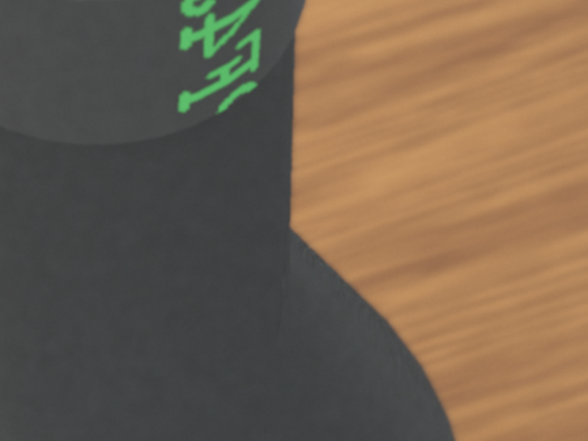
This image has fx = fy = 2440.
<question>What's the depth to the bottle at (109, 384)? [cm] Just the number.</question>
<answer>19.6</answer>
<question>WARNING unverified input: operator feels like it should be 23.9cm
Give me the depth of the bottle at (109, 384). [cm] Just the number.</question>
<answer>19.6</answer>
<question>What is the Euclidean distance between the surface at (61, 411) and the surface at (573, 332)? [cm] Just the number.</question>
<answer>29.2</answer>
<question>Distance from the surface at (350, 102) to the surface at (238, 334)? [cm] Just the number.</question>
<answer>31</answer>
